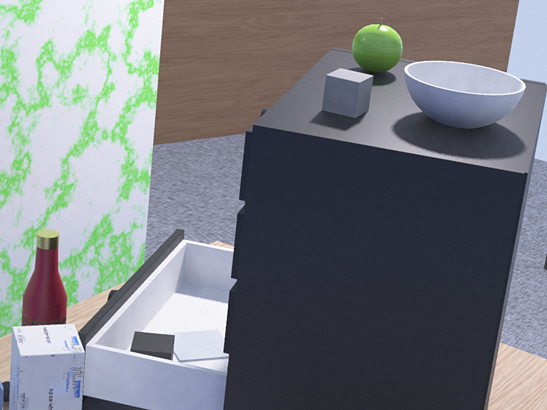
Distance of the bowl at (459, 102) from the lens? I'd say 1.41 m.
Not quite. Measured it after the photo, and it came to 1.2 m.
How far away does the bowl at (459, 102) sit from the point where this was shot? The camera is 1.2 m from the bowl at (459, 102).
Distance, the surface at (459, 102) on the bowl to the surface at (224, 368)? 0.42 m
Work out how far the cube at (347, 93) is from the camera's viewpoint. It's 1.23 m away.
